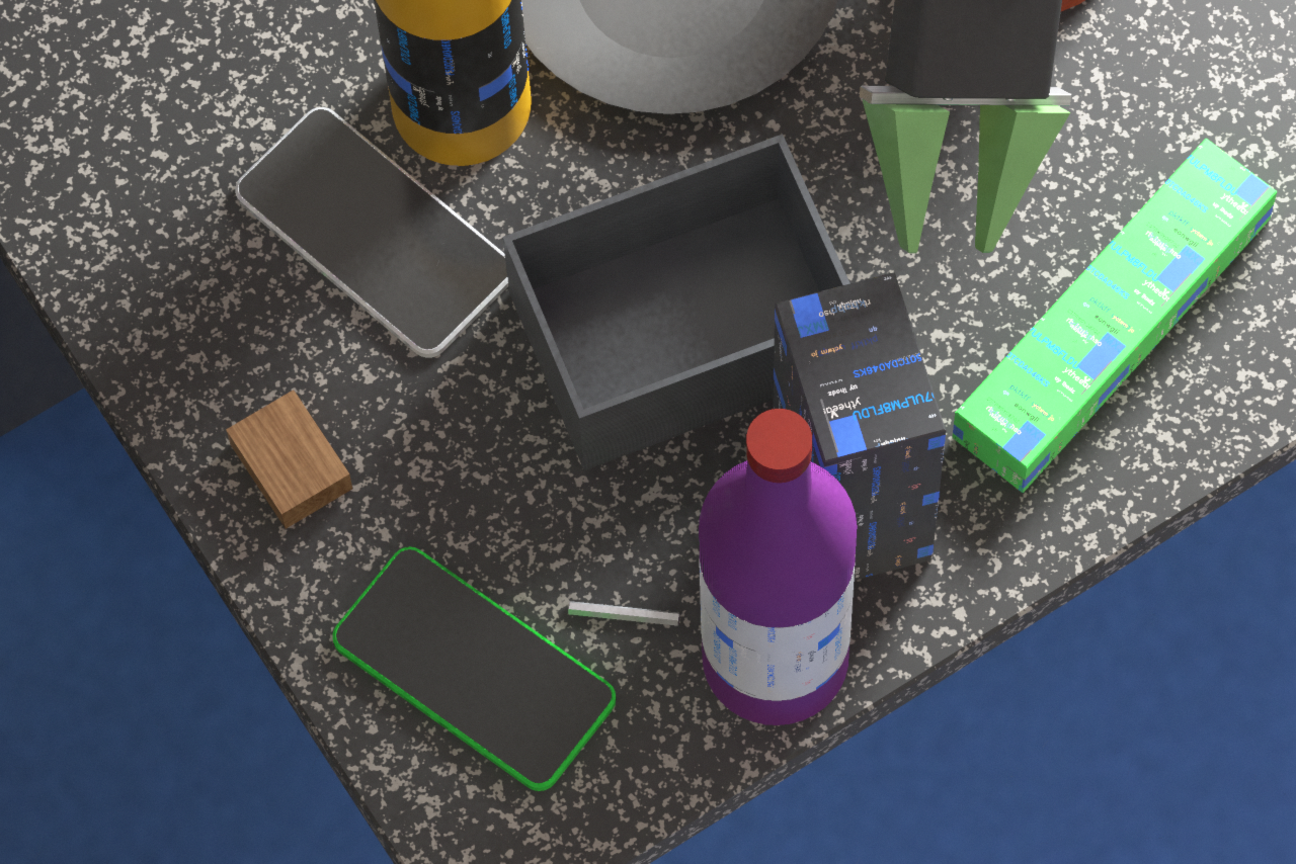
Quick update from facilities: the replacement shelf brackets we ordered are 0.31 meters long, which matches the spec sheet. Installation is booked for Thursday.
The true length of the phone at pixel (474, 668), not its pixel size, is 0.14 meters.
